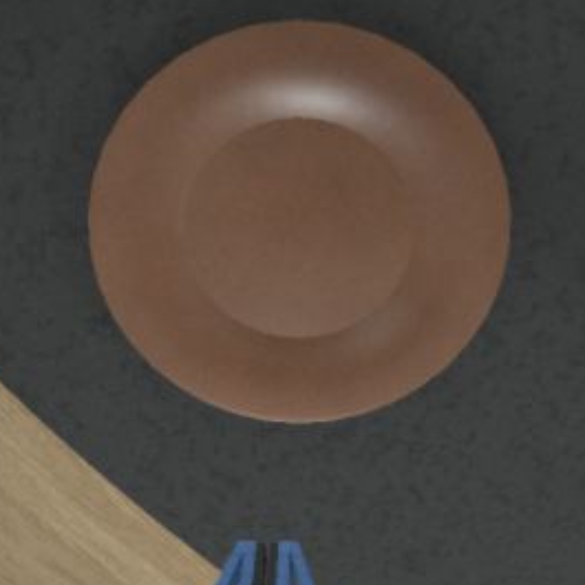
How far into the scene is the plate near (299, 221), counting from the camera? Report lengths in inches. around 8 inches
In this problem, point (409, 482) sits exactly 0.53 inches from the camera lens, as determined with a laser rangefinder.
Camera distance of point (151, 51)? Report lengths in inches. around 7 inches
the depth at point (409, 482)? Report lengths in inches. That 0.53 inches doesn't fit this picture. I'd estimate 9 inches.
